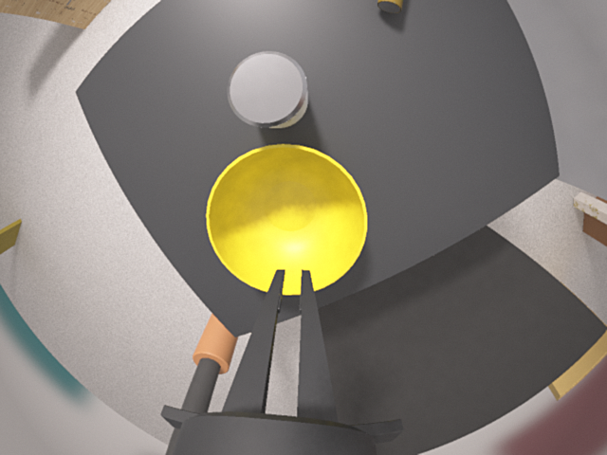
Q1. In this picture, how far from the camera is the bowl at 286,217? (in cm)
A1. The z-distance from the camera to the bowl at 286,217 is 35.3 cm.

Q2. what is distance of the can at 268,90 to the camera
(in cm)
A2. The range from the camera to the can at 268,90 is 19.4 cm.

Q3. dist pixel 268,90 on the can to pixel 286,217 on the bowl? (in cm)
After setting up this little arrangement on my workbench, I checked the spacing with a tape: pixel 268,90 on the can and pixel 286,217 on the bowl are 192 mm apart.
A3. The straight-line distance between pixel 268,90 on the can and pixel 286,217 on the bowl is 19.2 cm.

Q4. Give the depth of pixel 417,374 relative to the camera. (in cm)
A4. In camera coordinates, pixel 417,374 has a depth of 48.8 cm.

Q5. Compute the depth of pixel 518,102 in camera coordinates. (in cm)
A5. The distance from the camera to pixel 518,102 is 26.6 cm.

